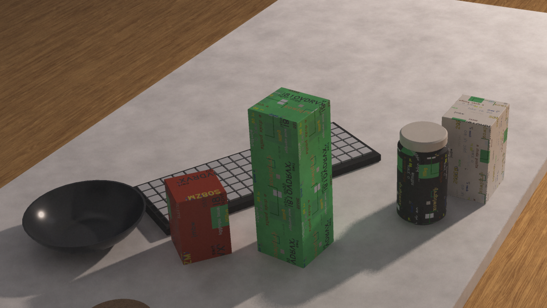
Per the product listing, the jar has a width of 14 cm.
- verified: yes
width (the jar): 14 cm
